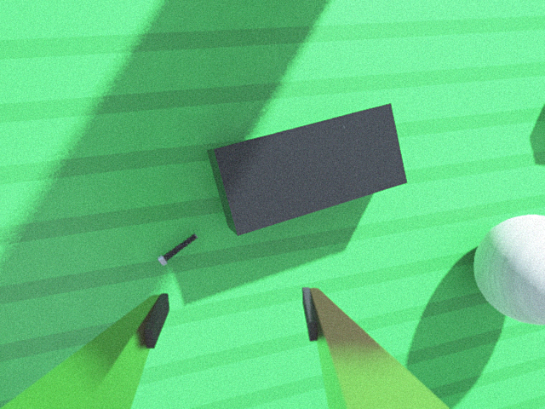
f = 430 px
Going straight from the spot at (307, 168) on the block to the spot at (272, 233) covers 0.048 m.
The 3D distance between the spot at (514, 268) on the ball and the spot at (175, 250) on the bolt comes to 0.181 m.
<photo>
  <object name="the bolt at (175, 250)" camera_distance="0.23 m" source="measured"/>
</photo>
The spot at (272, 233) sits 0.248 m from the camera.
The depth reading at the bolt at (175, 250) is 0.23 m.
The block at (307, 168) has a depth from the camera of 0.219 m.
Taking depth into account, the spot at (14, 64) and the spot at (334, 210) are 0.181 m apart.
